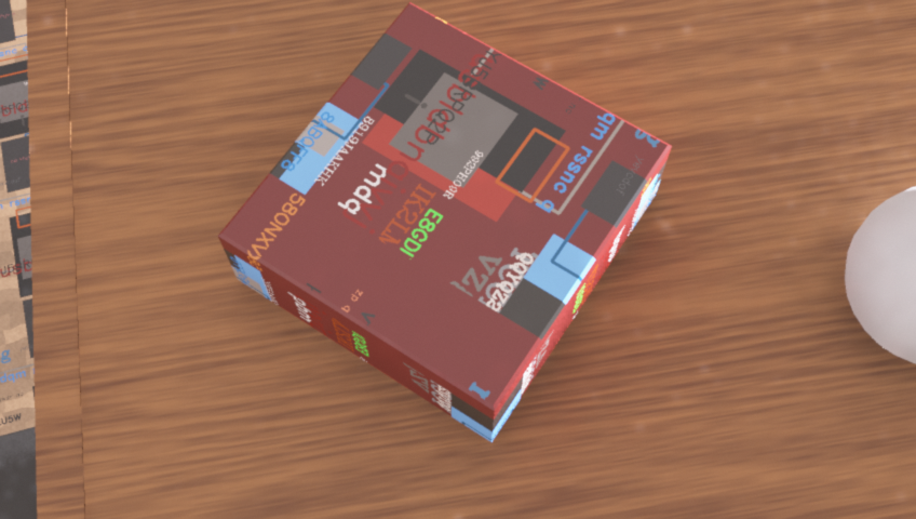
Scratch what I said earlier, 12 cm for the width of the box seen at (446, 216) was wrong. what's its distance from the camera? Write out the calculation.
Real size ≈ 7.8 cm
Opposite edges: (312, 121), (586, 297)
Size in pixels = √((586 - 312)² + (297 - 121)²) = 326 px
Focal length ≈ 1150 px
Distance from the camera = focal length · real size / size in pixels = 1150 · 7.8 / 326 = 27.5 cm
